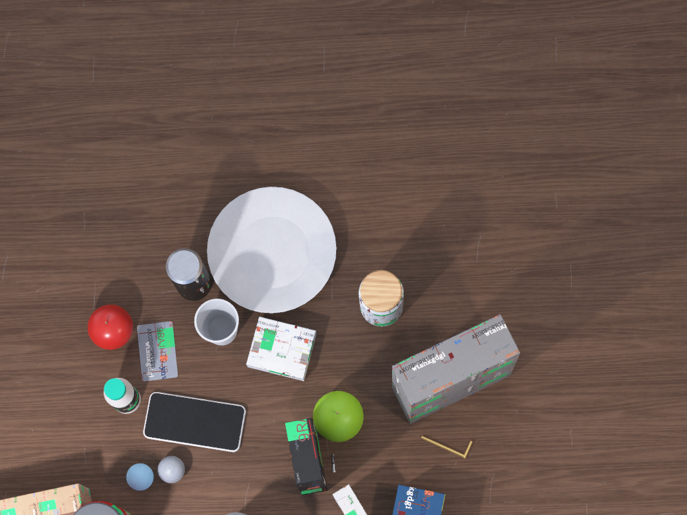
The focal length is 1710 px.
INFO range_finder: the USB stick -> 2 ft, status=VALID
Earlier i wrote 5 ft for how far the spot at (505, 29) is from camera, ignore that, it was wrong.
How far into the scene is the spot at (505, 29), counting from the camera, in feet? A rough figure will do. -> The distance from the camera to the spot at (505, 29) is 9 ft.
